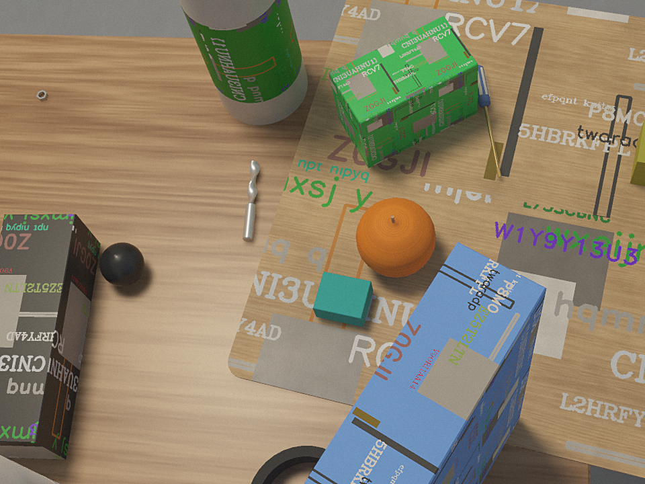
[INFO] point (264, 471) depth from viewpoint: 786 millimeters
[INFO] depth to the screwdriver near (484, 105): 911 millimeters
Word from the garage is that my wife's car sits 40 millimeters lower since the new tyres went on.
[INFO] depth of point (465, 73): 848 millimeters
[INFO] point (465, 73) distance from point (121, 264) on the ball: 343 millimeters
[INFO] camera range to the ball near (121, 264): 863 millimeters
